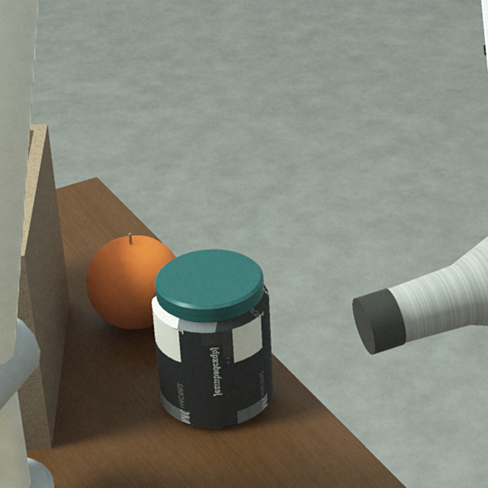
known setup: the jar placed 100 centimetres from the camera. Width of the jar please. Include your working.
Depth ≈ 100.0 cm (as stated)
Edges: (155, 341), (270, 335)
Size in pixels = sqrt((270 - 155)^2 + (341 - 335)^2) = 115 px
Focal length ≈ 1500 px
Real size = depth * size in pixels / focal length = 100.0 * 115 / 1500 = 7.7 cm
